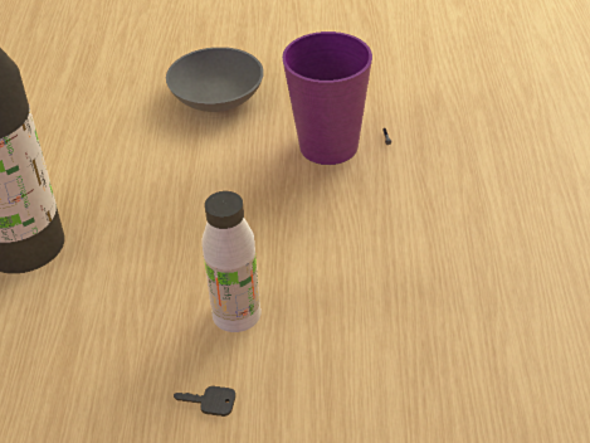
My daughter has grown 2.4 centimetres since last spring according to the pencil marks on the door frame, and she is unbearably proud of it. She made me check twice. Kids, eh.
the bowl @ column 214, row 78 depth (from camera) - 110.3 centimetres
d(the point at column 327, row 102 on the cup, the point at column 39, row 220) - 28.4 centimetres
